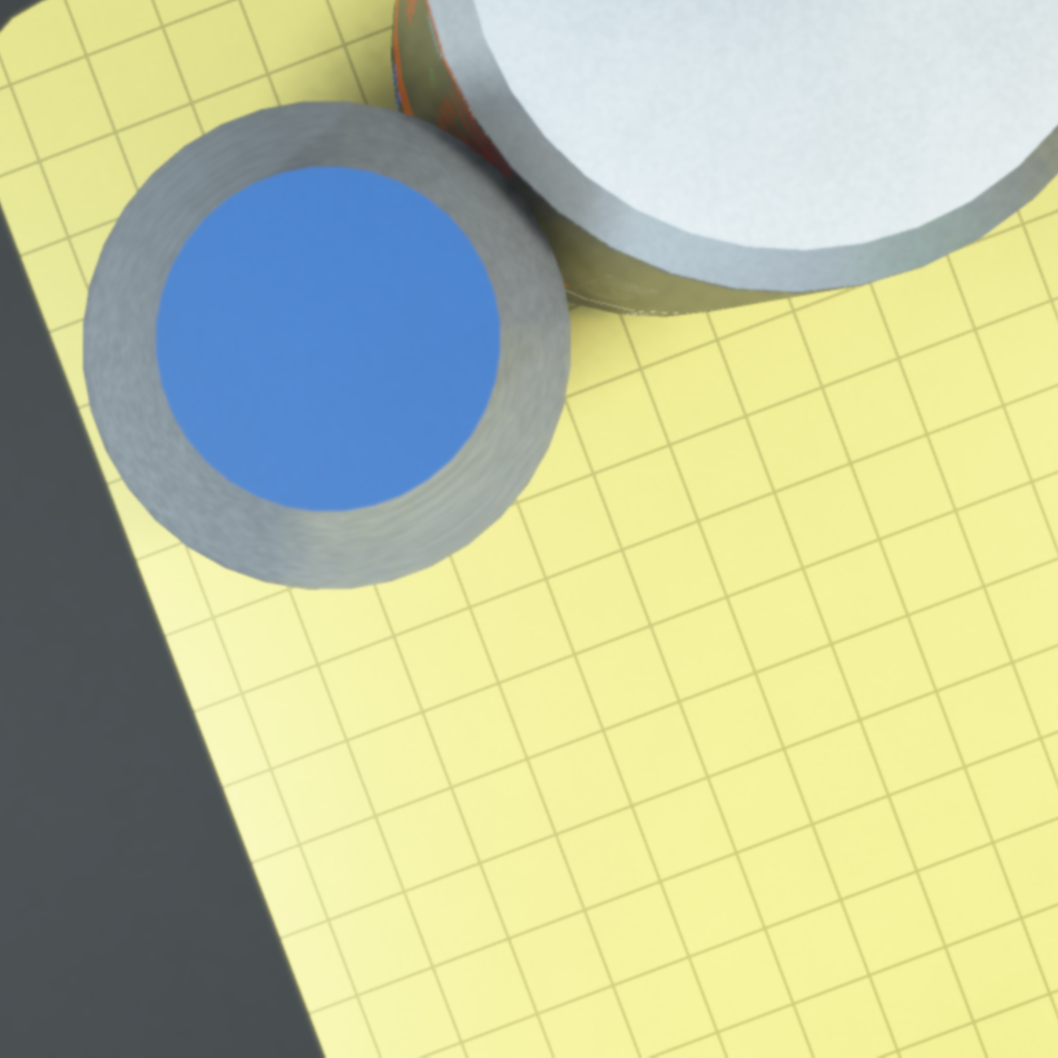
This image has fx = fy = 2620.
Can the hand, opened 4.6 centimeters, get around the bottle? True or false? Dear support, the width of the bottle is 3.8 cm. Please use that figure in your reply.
true

